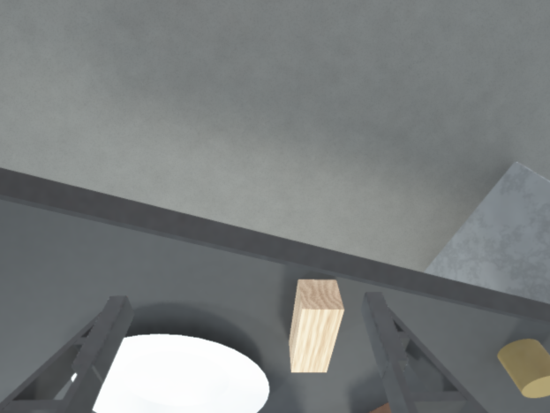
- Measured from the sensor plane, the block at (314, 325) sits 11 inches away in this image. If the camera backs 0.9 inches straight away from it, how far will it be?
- 11.9 inches
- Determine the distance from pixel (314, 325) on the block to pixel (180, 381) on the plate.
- About 8.5 inches
